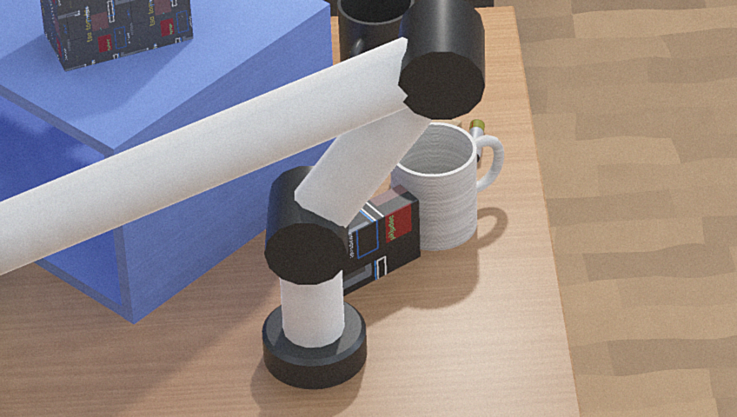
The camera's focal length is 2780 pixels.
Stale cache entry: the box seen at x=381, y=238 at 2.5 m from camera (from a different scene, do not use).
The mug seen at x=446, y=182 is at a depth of 2.4 m.
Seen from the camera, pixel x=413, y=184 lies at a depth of 2.4 m.
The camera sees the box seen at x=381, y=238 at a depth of 2.4 m.
